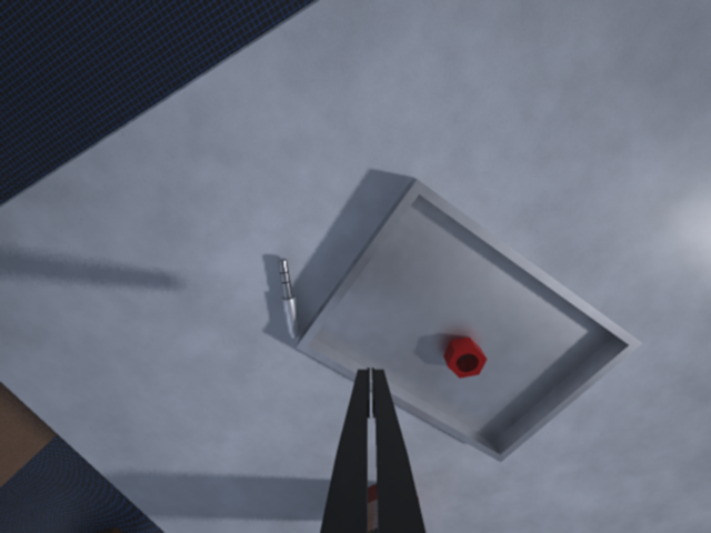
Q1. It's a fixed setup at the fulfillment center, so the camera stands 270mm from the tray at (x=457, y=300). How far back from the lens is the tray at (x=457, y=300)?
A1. 270mm.

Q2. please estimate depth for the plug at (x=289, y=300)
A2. About 265mm.

